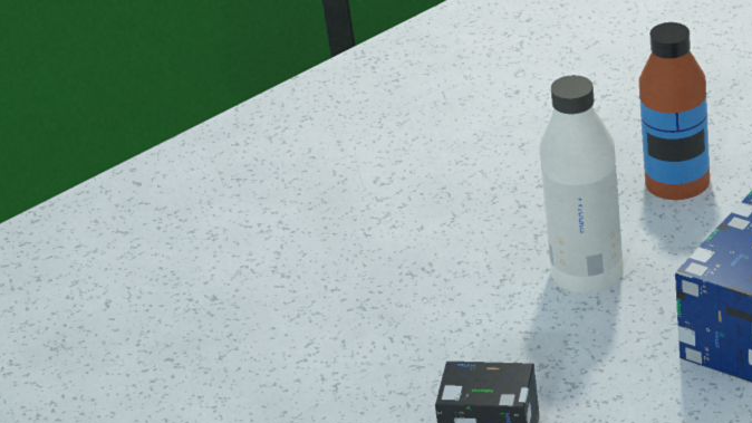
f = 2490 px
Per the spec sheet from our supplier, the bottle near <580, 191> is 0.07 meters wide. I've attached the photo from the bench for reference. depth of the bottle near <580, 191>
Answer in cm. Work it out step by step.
Physical size ≈ 7.0 cm, as given
Edges: (542, 186), (615, 180)
Apparent size = √((615 − 542)² + (186 − 180)²) = 73 px
Depth = focal length × physical size ÷ apparent size = 2490 × 7.0 ÷ 73 = 238.8 cm
